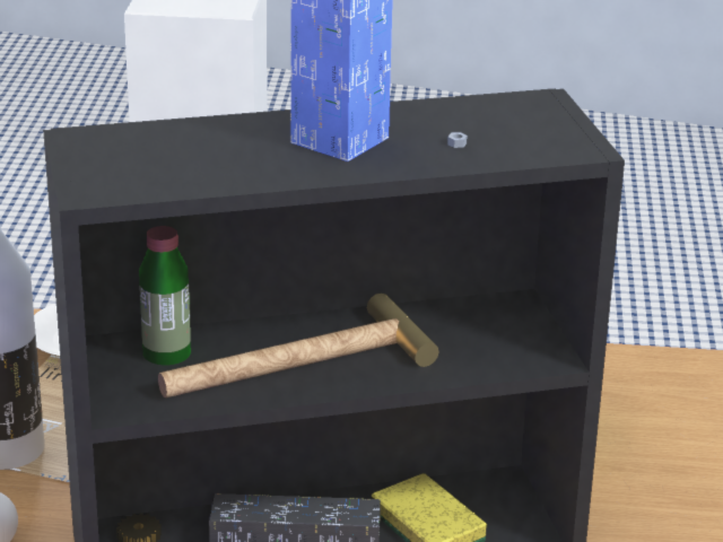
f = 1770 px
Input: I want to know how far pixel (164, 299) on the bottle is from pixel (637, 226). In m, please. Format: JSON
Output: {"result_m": 2.66}
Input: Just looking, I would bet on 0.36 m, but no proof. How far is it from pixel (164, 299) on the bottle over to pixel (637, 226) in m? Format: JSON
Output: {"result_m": 2.66}
